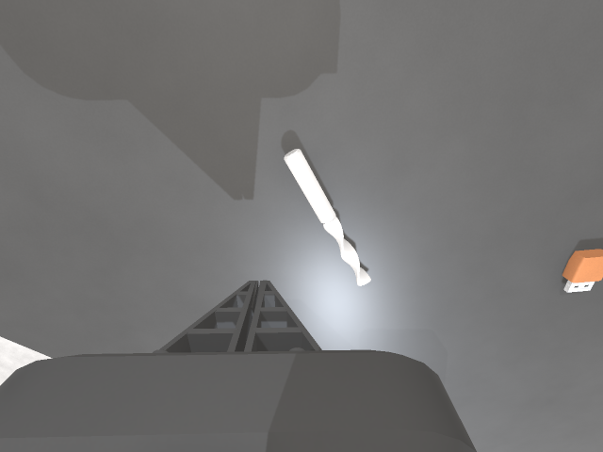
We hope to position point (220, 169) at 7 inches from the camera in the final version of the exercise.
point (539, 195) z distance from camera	6 inches
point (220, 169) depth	5 inches
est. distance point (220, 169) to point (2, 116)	4 inches
